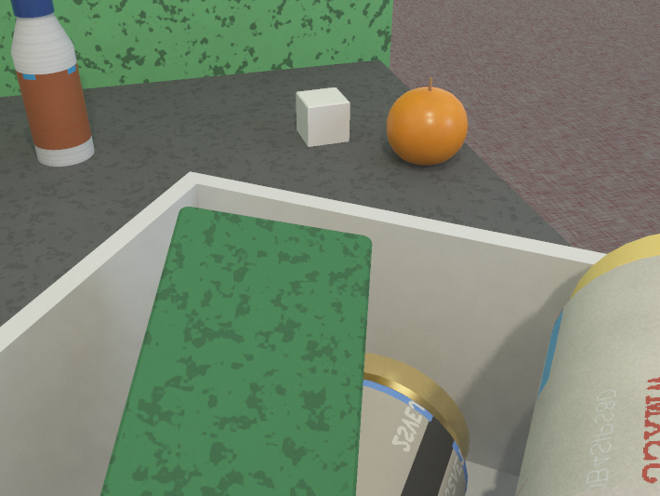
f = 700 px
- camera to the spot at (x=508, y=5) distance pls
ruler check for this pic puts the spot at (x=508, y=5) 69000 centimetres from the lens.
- Roughly 370.9 centimetres. The 69000 centimetres figure must have the wrong number or unit.
